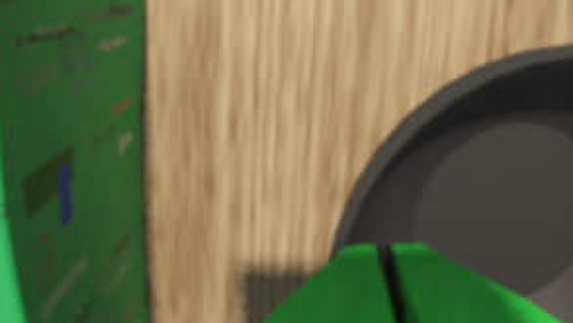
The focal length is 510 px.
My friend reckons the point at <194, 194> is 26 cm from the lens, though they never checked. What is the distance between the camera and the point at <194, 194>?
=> About 15.1 cm.
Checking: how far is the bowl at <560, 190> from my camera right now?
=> About 14 cm.
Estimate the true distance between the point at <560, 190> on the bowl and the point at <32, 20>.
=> About 14.5 cm.
